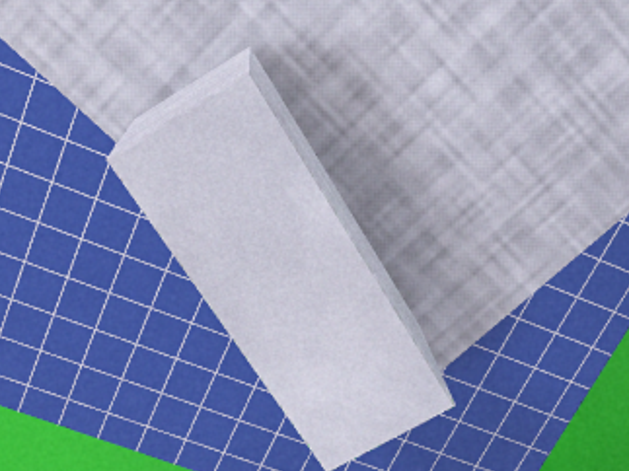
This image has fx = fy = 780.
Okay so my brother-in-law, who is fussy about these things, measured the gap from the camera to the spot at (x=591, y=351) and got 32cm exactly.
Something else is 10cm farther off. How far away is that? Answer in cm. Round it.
42
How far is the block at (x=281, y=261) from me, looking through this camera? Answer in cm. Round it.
23
